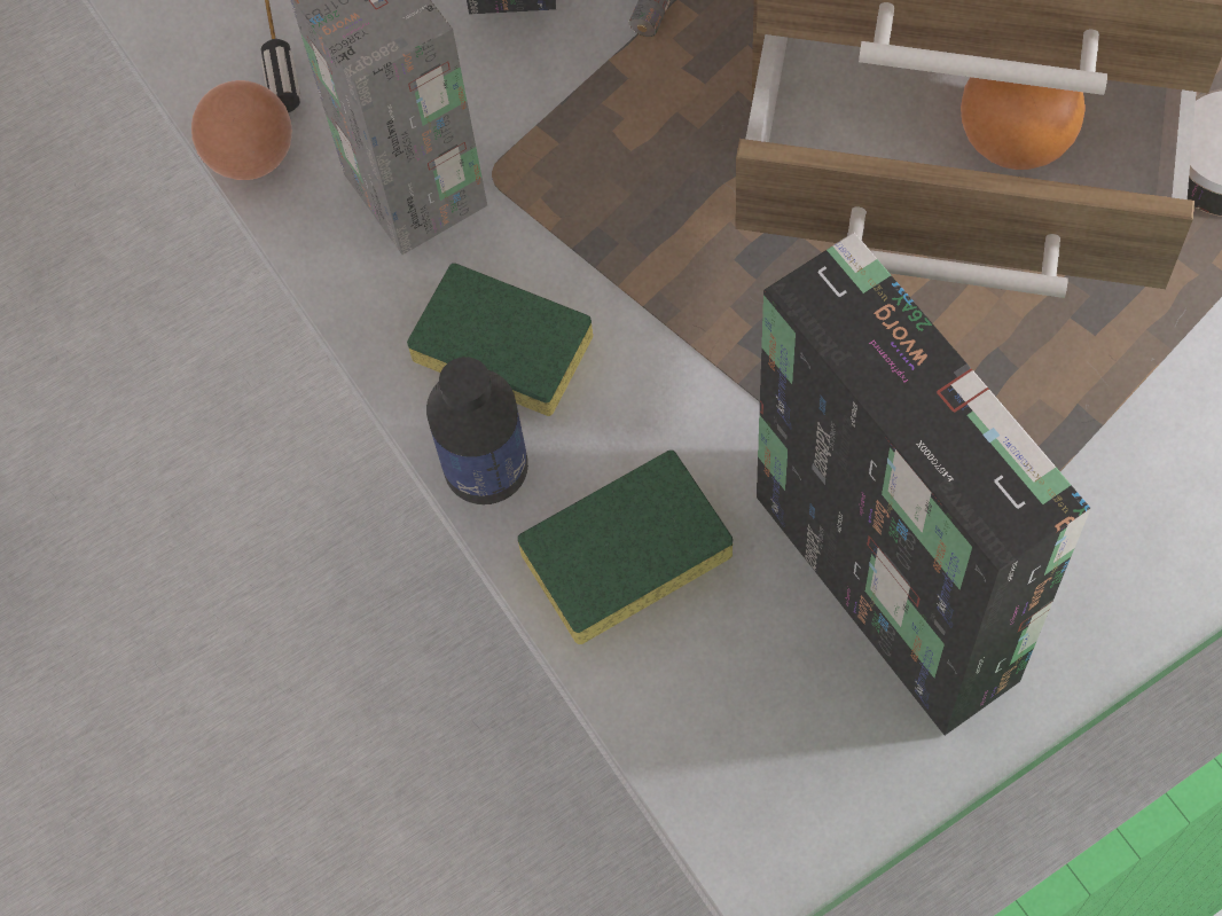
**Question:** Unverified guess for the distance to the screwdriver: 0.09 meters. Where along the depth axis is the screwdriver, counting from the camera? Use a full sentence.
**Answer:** The camera sees the screwdriver at a depth of 1.48 meters.

